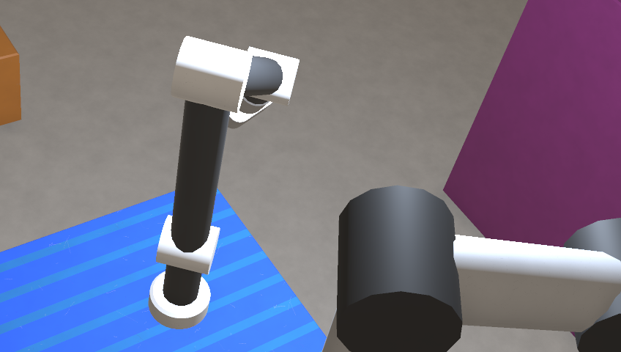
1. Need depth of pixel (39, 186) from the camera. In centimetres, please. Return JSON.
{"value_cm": 237.2}
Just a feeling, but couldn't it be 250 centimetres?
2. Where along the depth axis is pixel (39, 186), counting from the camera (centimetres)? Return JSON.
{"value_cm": 237.2}
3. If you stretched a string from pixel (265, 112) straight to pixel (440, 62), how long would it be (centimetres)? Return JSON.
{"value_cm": 65.3}
